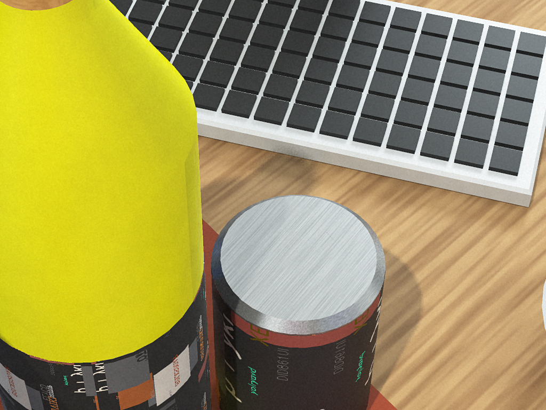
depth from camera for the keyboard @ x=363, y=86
74.4 centimeters
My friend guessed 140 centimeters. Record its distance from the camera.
74.4 centimeters
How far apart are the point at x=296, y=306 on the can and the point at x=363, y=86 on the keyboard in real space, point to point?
24.2 centimeters
